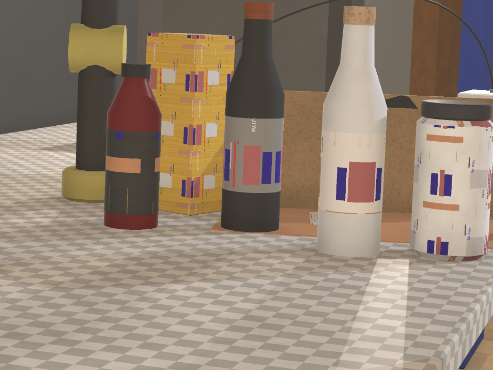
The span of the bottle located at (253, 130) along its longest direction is 0.8 feet.
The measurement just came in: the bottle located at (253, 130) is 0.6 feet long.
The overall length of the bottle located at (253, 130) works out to 0.6 feet.
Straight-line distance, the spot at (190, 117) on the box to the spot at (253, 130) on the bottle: 0.3 feet.
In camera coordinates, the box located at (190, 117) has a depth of 3.7 feet.
